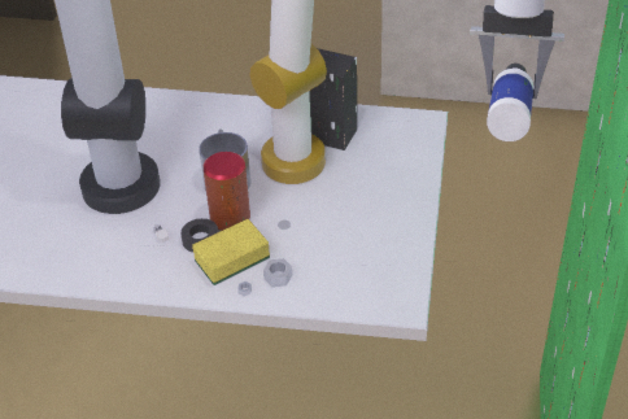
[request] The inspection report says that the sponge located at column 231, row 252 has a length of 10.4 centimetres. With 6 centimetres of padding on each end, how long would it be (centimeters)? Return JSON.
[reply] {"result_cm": 22.4}
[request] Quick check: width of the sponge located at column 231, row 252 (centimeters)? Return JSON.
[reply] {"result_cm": 7.2}
